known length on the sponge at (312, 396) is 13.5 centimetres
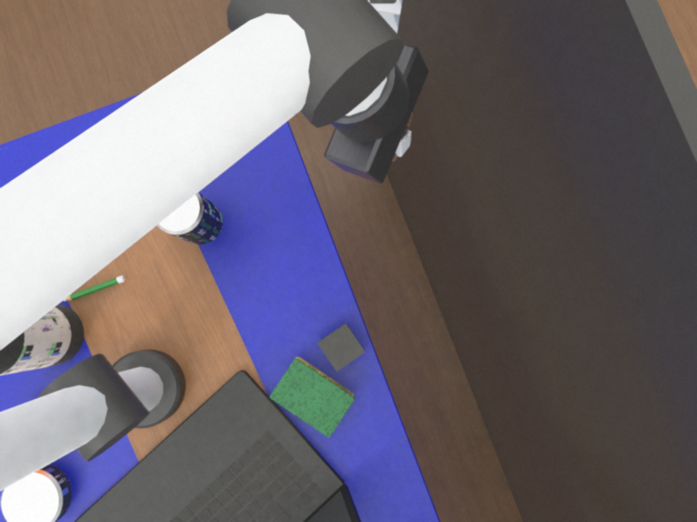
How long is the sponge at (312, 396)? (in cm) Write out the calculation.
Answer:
True span = 13.5 cm, as given
There's nothing to calculate: the length is 13.5 cm.
